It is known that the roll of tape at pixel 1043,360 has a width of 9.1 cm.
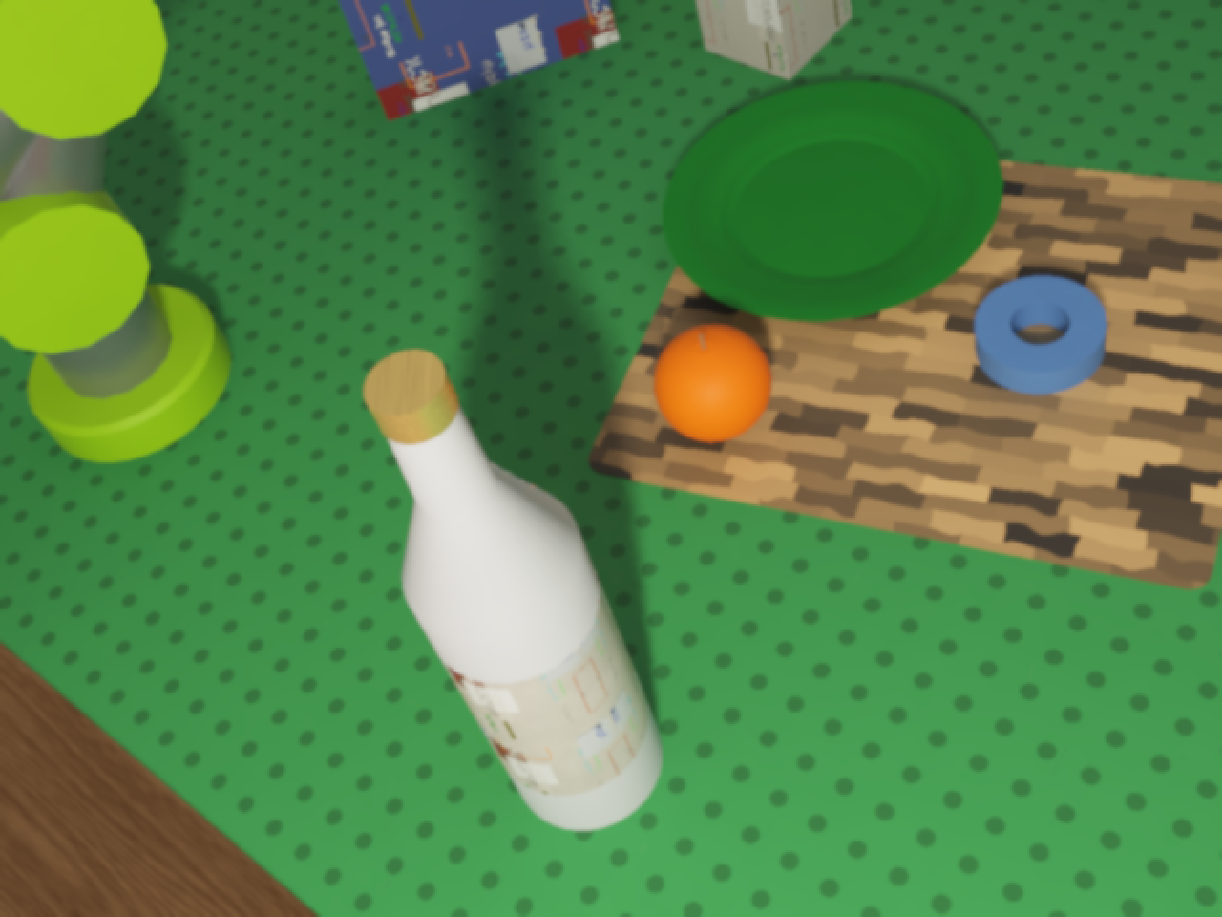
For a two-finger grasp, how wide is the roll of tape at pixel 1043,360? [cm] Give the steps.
Actual size = 9.1 cm (from the question)
So the width is 9.1 cm.
